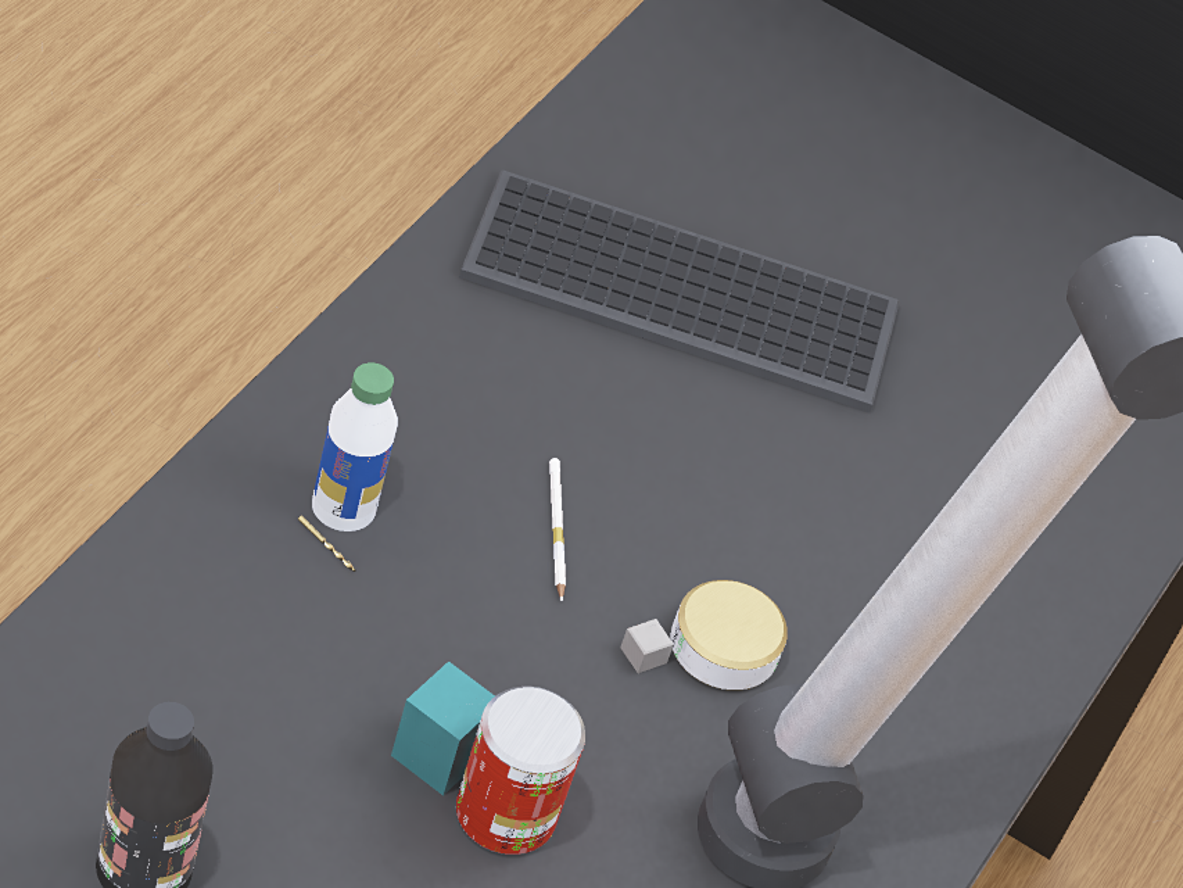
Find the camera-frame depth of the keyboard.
around 2.65 m
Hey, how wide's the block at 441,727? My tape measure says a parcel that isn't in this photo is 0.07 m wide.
around 0.06 m
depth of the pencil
around 2.46 m
